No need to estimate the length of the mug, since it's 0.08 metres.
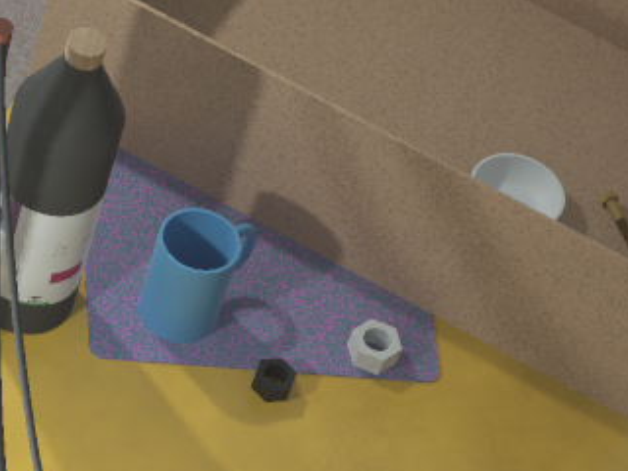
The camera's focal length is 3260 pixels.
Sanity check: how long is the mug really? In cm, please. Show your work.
Physical span = 8.0 cm (as stated)
No estimate is needed, so the answer is 8.0 cm.
